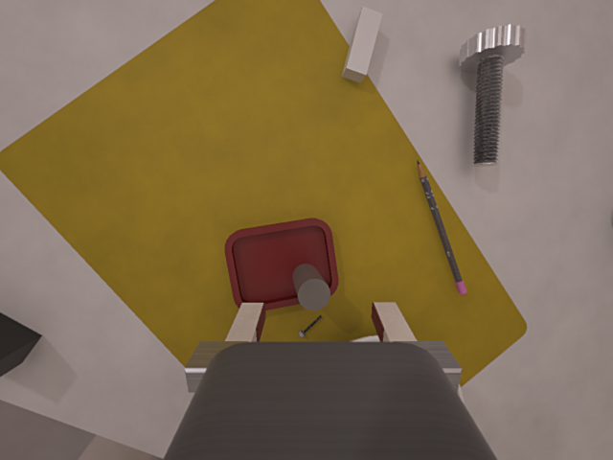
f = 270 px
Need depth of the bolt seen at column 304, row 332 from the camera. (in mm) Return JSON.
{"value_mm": 258}

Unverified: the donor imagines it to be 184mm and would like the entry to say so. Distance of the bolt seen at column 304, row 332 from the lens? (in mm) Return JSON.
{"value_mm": 258}

